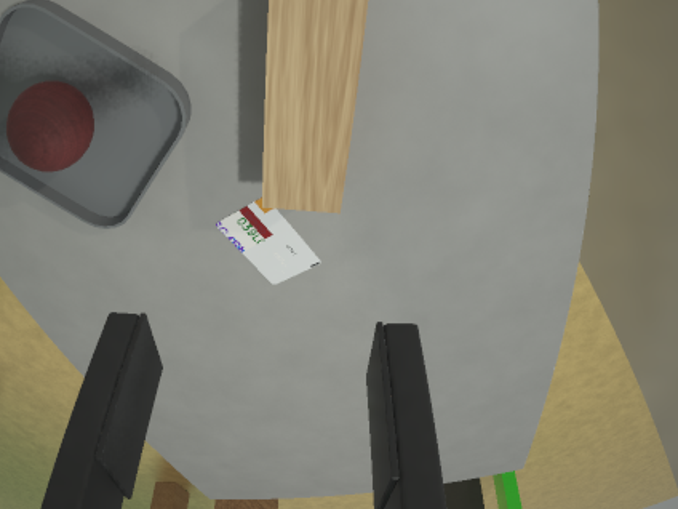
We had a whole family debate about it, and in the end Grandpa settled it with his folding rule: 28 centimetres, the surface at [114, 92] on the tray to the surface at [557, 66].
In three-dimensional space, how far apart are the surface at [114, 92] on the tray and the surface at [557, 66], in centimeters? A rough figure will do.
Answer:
28 centimetres.
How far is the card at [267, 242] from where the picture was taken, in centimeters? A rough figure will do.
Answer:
35 centimetres.
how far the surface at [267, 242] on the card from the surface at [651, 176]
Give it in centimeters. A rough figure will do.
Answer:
58 centimetres.
